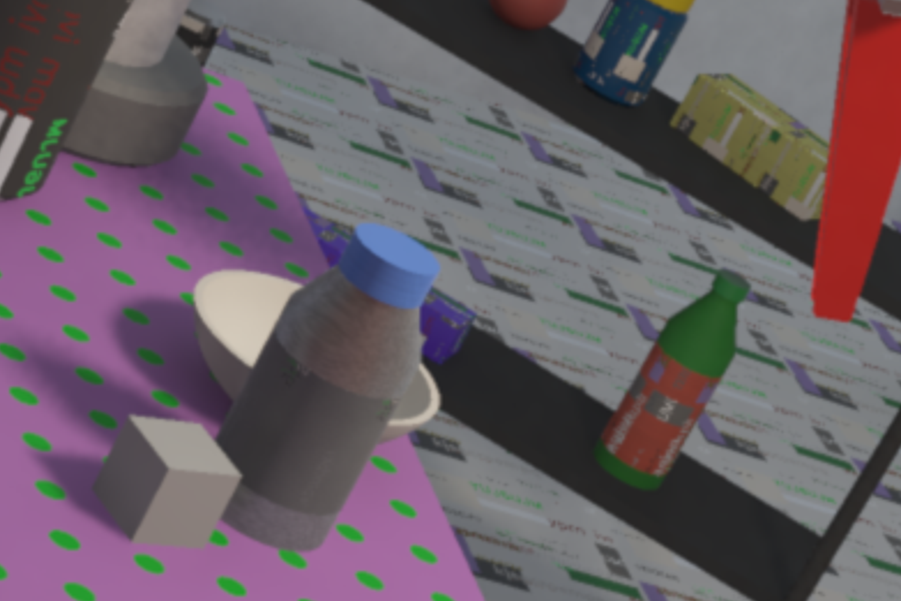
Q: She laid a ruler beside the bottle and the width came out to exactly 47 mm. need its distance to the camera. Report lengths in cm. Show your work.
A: Physical size = 4.7 cm, as given
Edges: (260, 350), (388, 419)
Size in pixels = sqrt((388 - 260)^2 + (419 - 350)^2) = 145 px
Focal length ≈ 3270 px
Distance = focal length * physical size / size in pixels = 3270 * 4.7 / 145 = 106.0 cm
